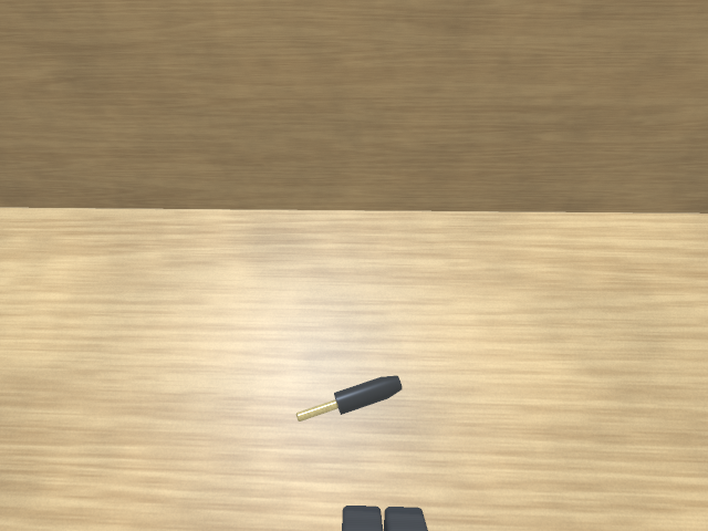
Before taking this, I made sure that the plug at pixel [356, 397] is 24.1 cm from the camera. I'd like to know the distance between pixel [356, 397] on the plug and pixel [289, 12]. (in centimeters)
approximately 33.4 cm

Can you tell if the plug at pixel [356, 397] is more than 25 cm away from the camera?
nope

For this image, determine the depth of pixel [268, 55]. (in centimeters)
approximately 50.3 cm

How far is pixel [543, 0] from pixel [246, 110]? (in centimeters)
approximately 25.8 cm

